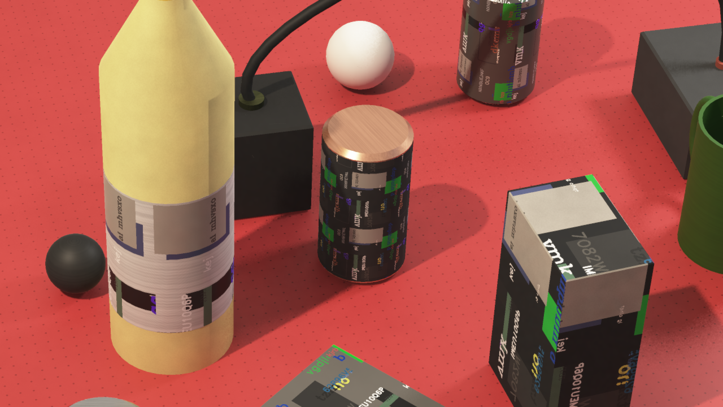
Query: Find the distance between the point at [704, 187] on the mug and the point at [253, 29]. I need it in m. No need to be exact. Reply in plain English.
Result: About 0.5 m.
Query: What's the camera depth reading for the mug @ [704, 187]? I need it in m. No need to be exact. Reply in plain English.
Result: 1.5 m.
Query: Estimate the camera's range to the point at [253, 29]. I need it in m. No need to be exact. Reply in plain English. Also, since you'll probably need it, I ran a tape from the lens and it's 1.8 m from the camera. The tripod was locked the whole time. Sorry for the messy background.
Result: 1.8 m.
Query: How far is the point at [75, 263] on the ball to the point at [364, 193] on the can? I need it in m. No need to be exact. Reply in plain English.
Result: Straight line: 0.2 m.
